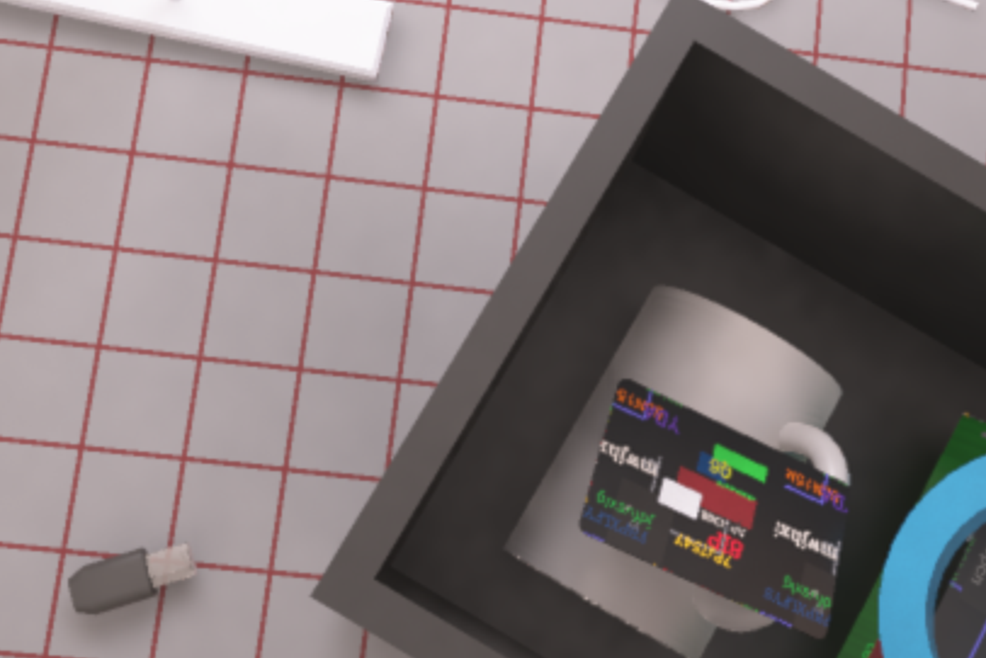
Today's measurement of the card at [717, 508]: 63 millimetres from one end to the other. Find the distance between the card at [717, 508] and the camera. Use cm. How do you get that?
Actual size = 6.3 cm (from the question)
Opposite edges: (598, 452), (837, 560)
Apparent size = sqrt((837 - 598)**2 + (560 - 452)**2) = 262 px
Focal length ~ 1700 px
Distance from the camera = focal length * actual size / apparent size = 1700 * 6.3 / 262 = 40.9 cm
